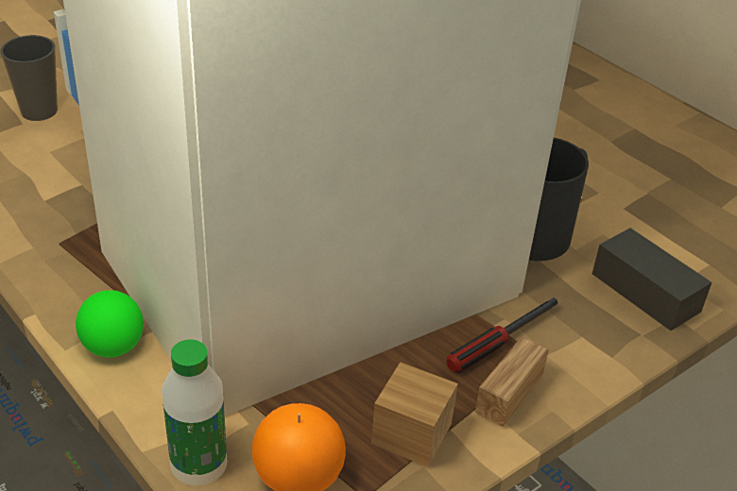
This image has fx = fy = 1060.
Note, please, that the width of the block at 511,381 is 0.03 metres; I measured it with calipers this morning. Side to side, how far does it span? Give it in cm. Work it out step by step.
Physical size ≈ 3.0 cm (your figure)
No estimate is needed, so the answer is 3.0 cm.
